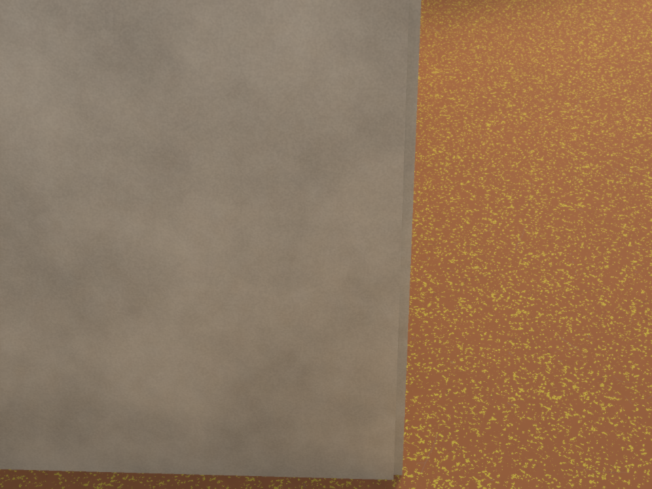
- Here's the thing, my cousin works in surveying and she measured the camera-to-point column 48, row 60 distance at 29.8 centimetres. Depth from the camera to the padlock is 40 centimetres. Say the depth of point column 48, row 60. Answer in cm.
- 29.8 centimetres
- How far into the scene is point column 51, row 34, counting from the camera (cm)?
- about 29.3 centimetres
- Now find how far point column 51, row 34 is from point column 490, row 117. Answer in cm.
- about 39.6 centimetres
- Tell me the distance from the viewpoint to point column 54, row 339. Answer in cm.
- about 36.2 centimetres
